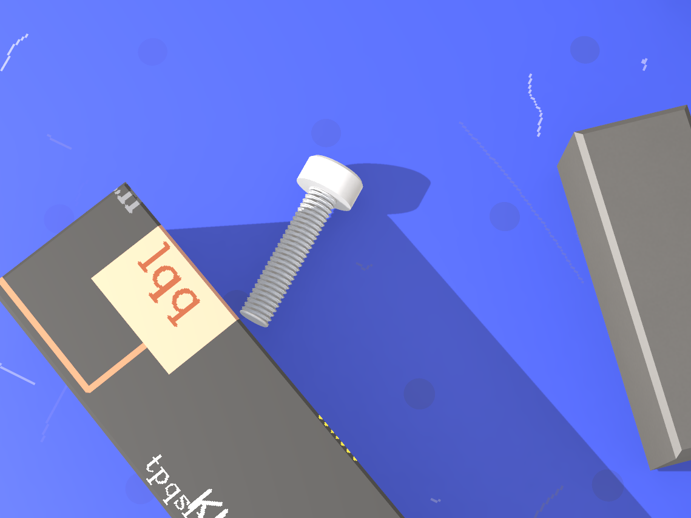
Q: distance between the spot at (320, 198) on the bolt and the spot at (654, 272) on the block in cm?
8.2 cm.

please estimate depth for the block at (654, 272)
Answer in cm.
32.6 cm.

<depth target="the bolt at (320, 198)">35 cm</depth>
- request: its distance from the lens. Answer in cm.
35 cm.

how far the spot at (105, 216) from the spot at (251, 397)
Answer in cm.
5.2 cm.

